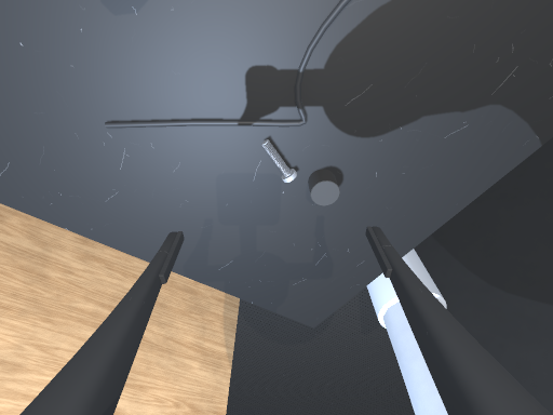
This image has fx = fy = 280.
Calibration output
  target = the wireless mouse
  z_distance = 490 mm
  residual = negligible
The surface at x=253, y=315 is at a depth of 1591 mm.
